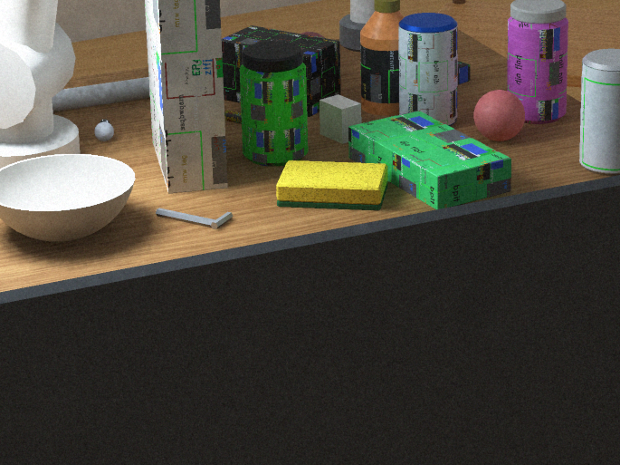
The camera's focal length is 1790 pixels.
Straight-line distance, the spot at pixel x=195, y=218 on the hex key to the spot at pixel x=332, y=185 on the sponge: 0.5 feet.
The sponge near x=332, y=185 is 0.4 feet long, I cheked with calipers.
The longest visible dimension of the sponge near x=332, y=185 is 0.4 feet.
